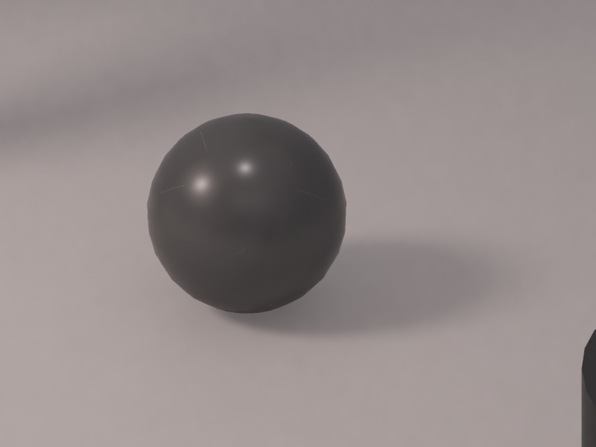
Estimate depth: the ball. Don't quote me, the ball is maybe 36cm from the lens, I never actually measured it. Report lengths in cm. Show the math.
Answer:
Physical span ≈ 6.4 cm
Edges: (158, 257), (334, 169)
Span in the image = √((334 − 158)² + (257 − 169)²) = 197 px
Focal length ≈ 1270 px
Depth = focal length × physical span / span in the image = 1270 × 6.4 / 197 = 41.3 cm
